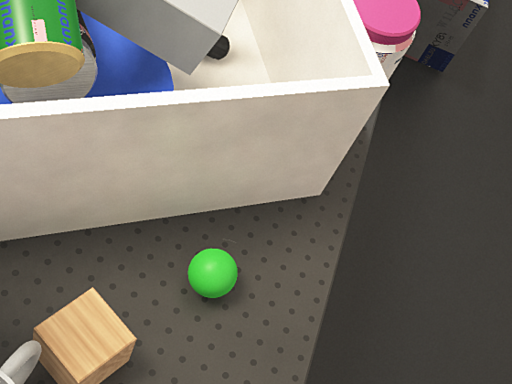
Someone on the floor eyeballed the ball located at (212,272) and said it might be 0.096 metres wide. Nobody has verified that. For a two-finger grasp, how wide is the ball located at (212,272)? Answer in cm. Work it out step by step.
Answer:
Distance from the camera ≈ 64.3 cm
Edges: (188, 273), (237, 273)
Size in the image = 237 − 188 = 49 px
Focal length ≈ 810 px
Actual size = distance from the camera × size in the image / focal length = 64.3 × 49 / 810 = 3.9 cm
